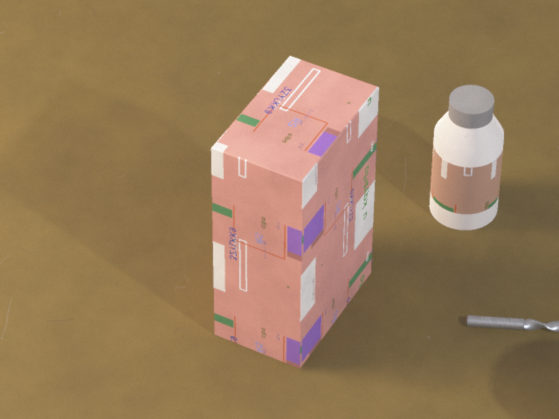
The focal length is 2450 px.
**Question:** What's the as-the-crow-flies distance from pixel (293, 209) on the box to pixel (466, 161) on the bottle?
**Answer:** 0.19 m.

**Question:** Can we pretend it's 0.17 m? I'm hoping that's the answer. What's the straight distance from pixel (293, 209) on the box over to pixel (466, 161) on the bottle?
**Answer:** 0.19 m.

